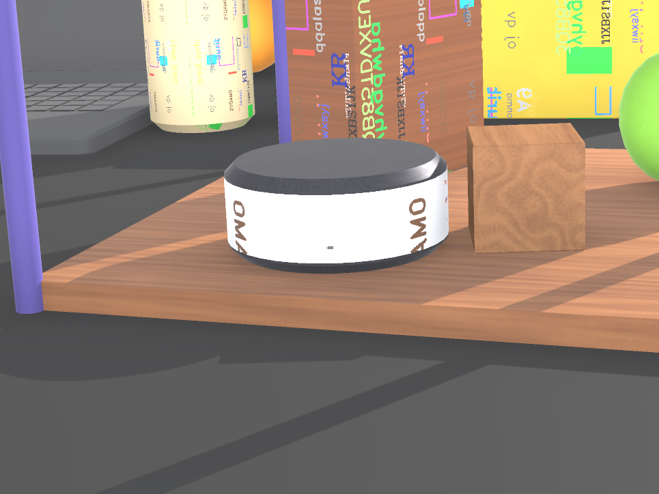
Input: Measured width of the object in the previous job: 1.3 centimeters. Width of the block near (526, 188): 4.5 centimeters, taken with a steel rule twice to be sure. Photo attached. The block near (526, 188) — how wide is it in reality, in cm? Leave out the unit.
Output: 4.5
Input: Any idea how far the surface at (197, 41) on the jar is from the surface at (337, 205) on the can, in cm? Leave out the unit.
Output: 38.7
